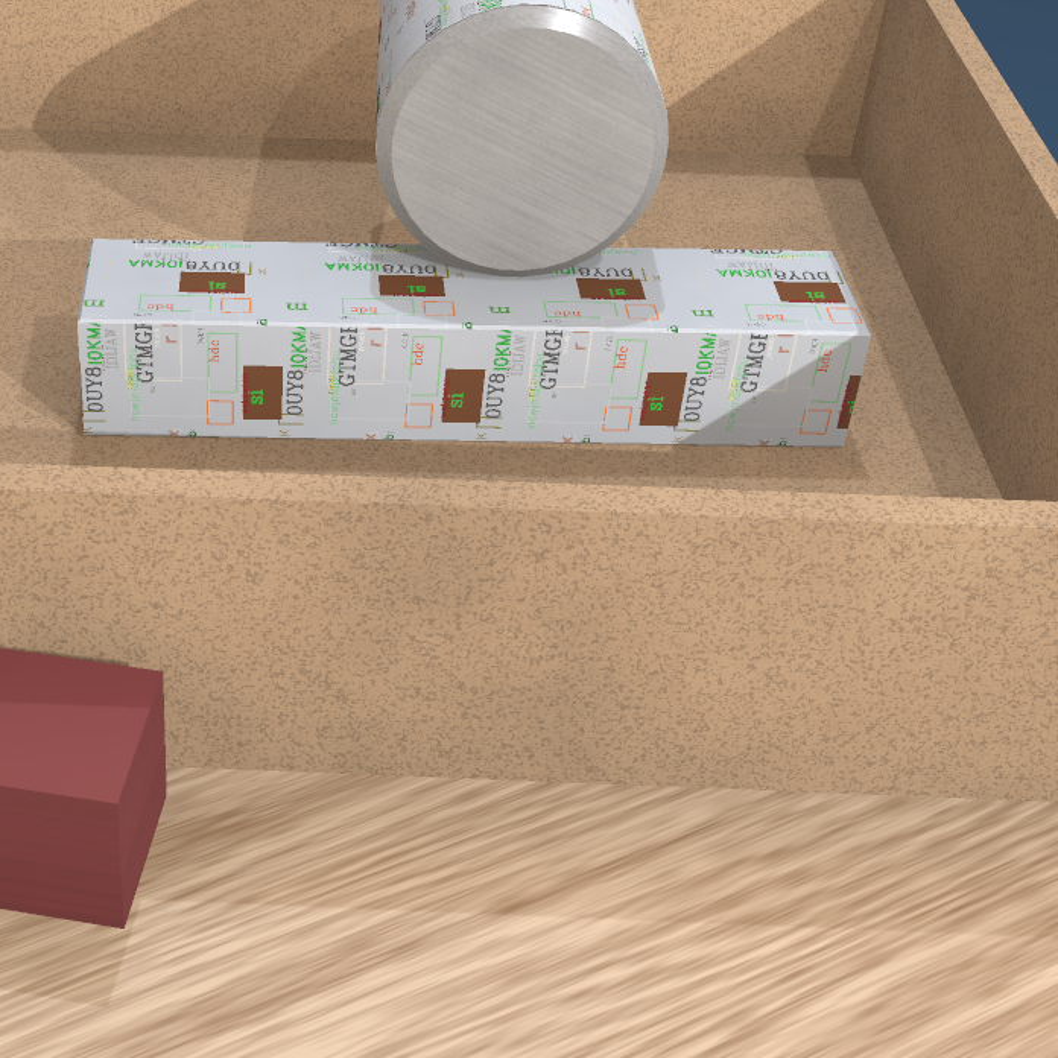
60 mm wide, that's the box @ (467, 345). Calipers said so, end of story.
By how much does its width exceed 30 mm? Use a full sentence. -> Going by the figure you gave, it's 30 mm.
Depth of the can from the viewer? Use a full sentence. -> Along the camera's viewing axis, the can is 615 mm out.
